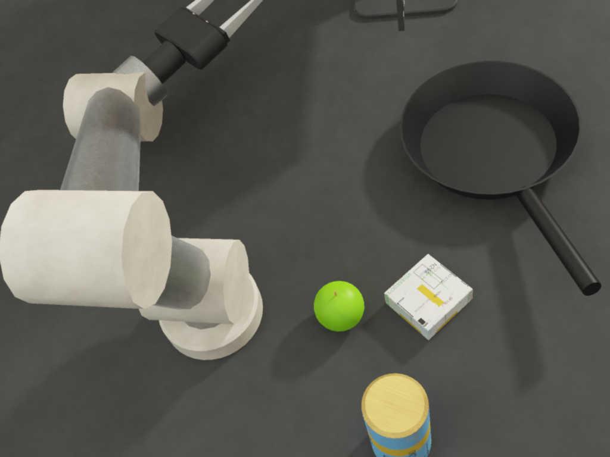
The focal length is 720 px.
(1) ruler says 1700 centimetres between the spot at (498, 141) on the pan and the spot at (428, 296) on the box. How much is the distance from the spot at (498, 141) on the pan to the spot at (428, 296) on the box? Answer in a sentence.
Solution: Roughly 27.7 centimetres. The 1700 centimetres figure must have the wrong number or unit.
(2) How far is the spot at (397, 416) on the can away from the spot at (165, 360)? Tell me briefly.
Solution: Close to 34.2 centimetres.
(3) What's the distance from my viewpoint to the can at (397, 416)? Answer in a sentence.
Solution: The camera is 69.6 centimetres from the can at (397, 416).
